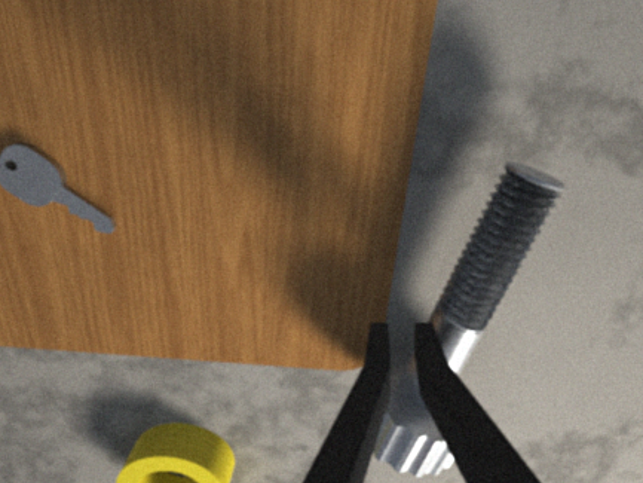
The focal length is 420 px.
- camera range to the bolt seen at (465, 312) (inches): 6
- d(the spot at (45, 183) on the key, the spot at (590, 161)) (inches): 8
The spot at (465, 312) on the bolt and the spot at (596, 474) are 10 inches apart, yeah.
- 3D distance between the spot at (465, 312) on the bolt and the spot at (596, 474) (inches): 10
